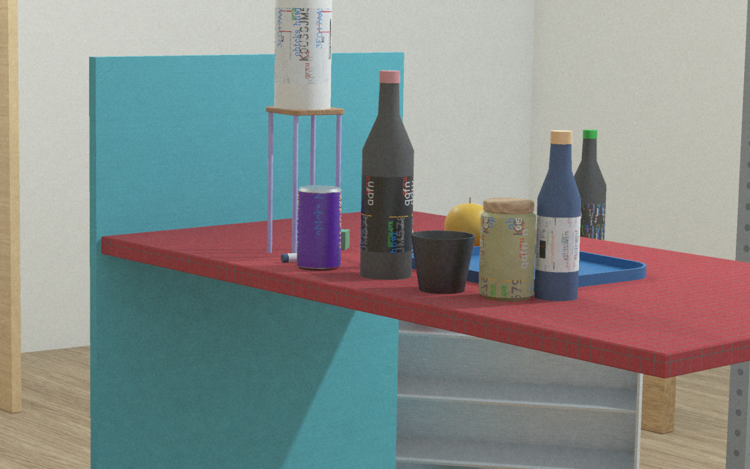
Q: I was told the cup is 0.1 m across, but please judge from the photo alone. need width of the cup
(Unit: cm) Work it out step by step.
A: Distance from the camera ≈ 247.4 cm
Edges: (415, 262), (469, 262)
Apparent size = 469 - 415 = 54 px
Focal length ≈ 1780 px
Actual size = distance from the camera * apparent size / focal length = 247.4 * 54 / 1780 = 7.5 cm
